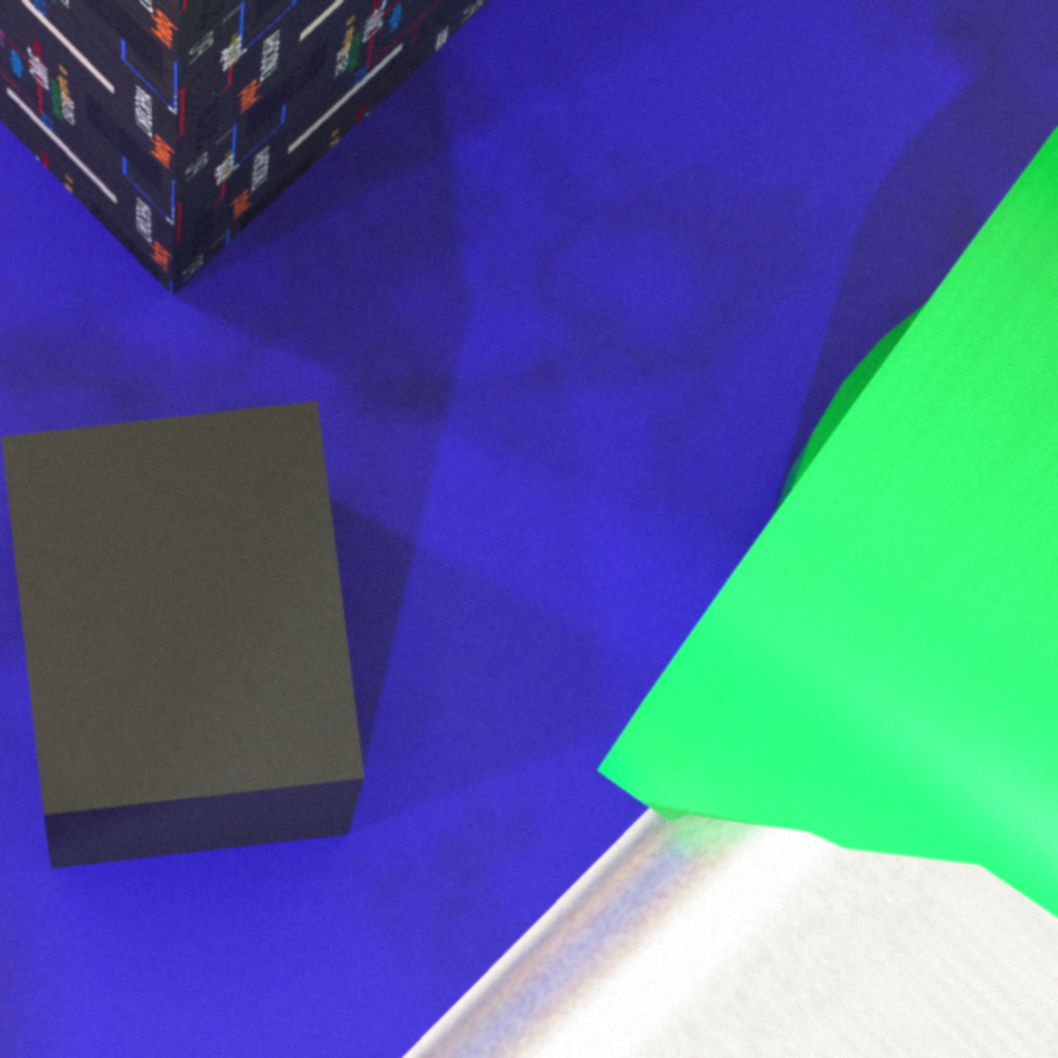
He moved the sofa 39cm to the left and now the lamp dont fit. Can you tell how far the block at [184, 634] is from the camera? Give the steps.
Physical size ≈ 4.6 cm
Endpoints: (25, 652), (343, 616)
Size in pixels = √((343 - 25)² + (652 - 616)²) = 320 px
Focal length ≈ 5230 px
Distance = focal length · physical size / size in pixels = 5230 · 4.6 / 320 = 75.2 cm
